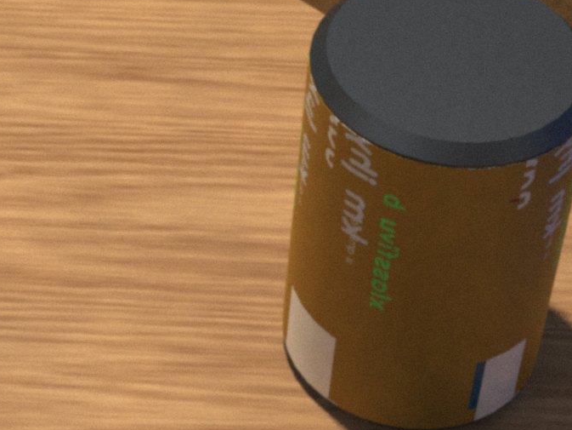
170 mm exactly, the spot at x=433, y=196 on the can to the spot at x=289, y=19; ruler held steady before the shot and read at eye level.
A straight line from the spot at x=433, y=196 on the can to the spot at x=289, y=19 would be 170 mm long.
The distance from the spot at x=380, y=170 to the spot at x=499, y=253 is 34 mm.
